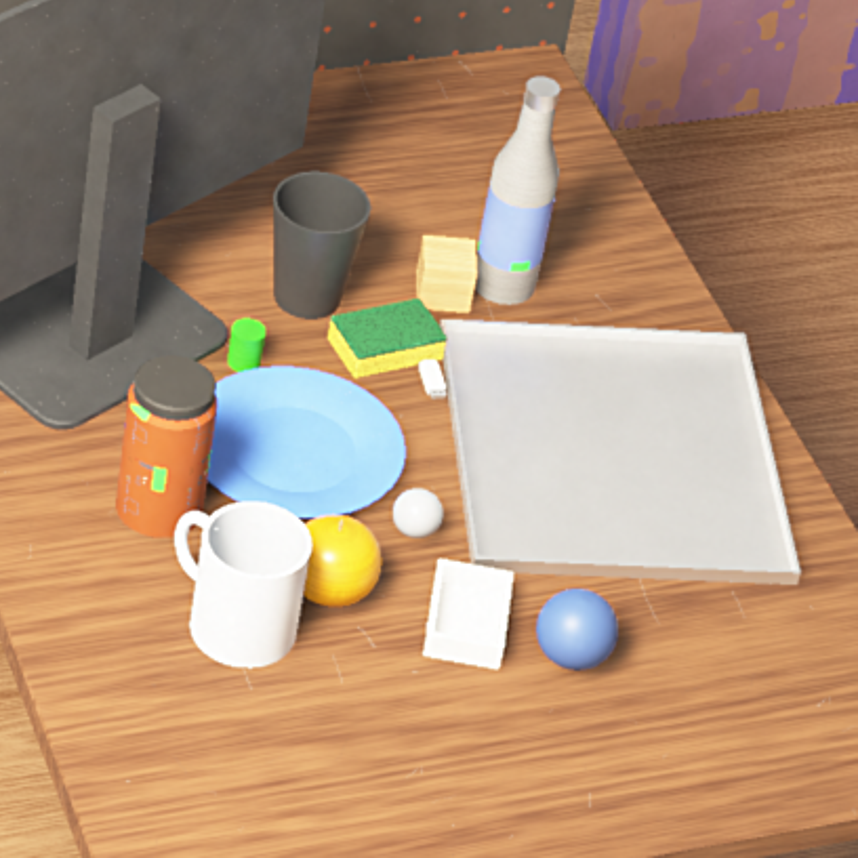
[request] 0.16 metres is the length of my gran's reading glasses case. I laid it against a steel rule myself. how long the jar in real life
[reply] around 0.16 metres
